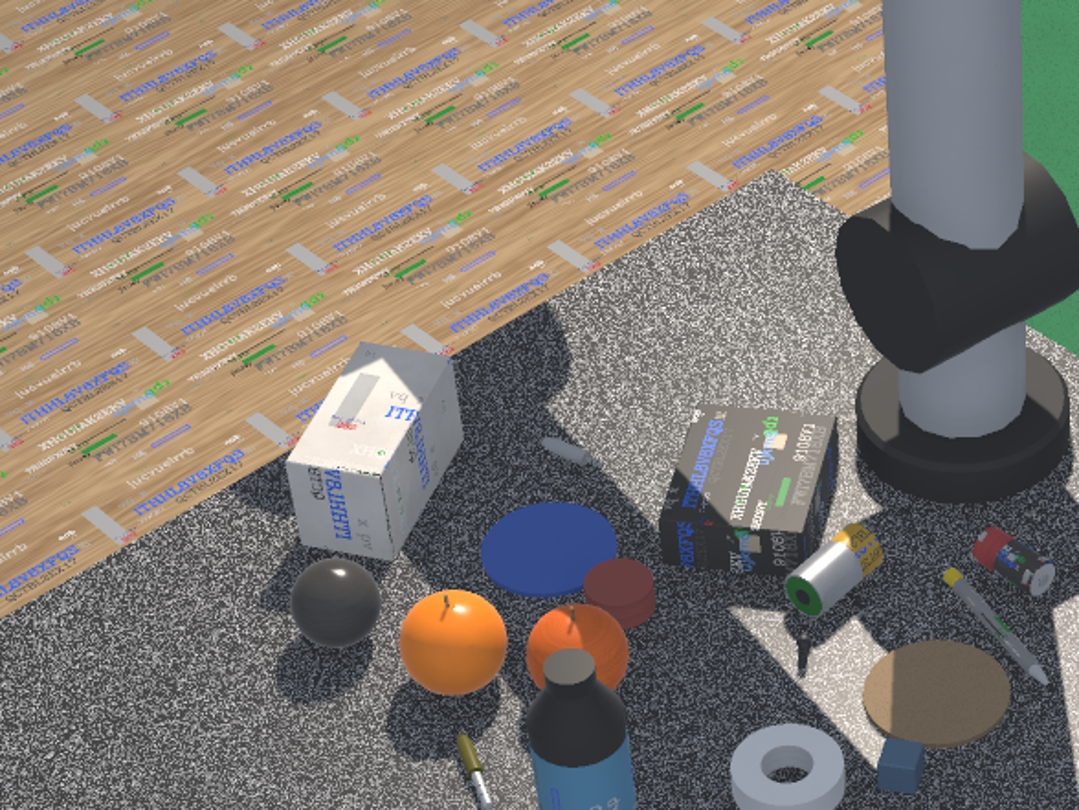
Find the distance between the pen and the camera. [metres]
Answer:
Around 2.19 metres.
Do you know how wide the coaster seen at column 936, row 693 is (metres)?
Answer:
Around 0.09 metres.
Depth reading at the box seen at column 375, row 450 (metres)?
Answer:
Around 2.23 metres.
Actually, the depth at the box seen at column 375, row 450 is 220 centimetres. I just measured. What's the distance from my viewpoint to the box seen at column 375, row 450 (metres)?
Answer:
2.2 metres.
